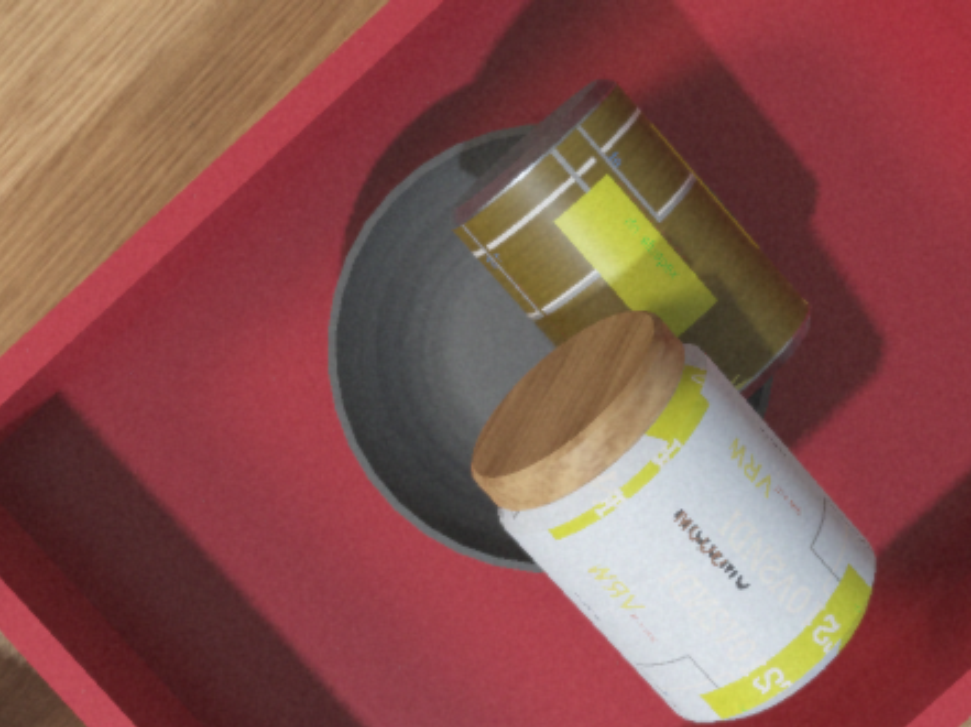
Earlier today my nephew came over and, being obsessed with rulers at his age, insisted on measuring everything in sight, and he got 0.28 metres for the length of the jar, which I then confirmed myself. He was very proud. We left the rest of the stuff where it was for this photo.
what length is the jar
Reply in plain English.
The span of the jar along its longest direction is 0.28 metres.
